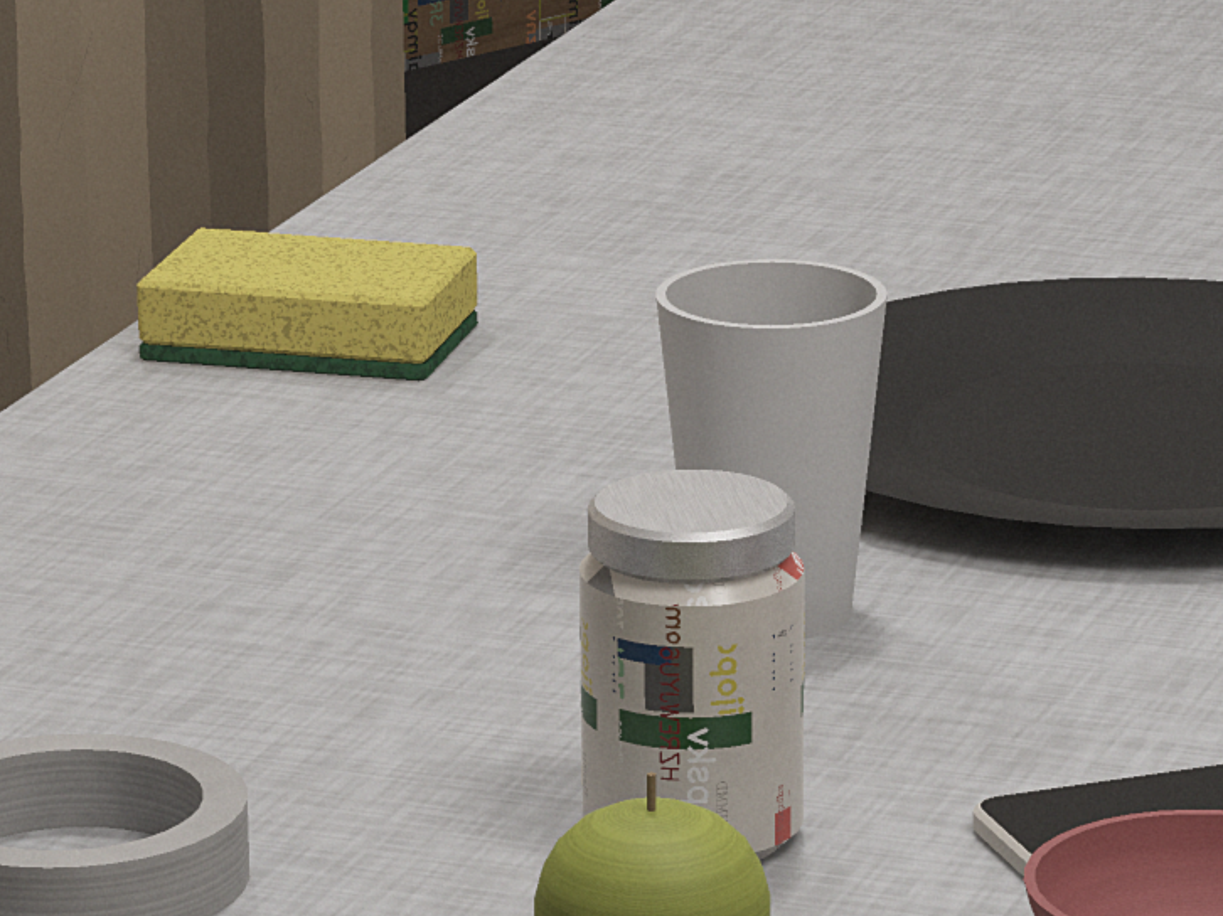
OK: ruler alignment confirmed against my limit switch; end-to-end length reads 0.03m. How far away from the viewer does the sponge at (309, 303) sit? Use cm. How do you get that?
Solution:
True size ≈ 12.2 cm
Edge pixels: (136, 292), (477, 316)
Apparent size = √((477 − 136)² + (316 − 292)²) = 342 px
Focal length ≈ 6350 px
Distance = focal length × true size / apparent size = 6350 × 12.2 / 342 = 226.5 cm
